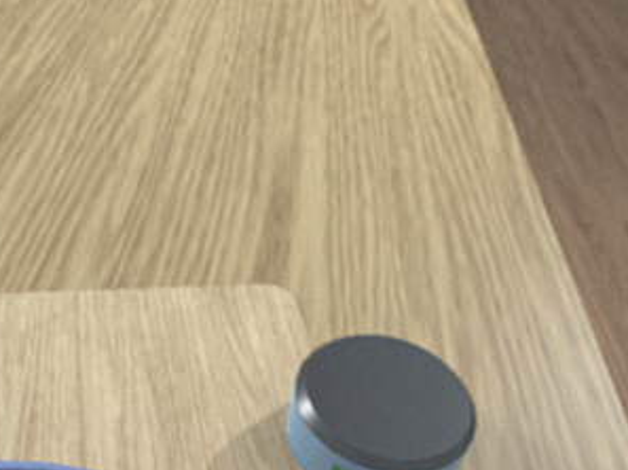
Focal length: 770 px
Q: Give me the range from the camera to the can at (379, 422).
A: 33.3 centimetres
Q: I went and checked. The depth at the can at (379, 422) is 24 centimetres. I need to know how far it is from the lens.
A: 24 centimetres
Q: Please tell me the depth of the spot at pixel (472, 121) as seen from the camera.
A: 49.4 centimetres
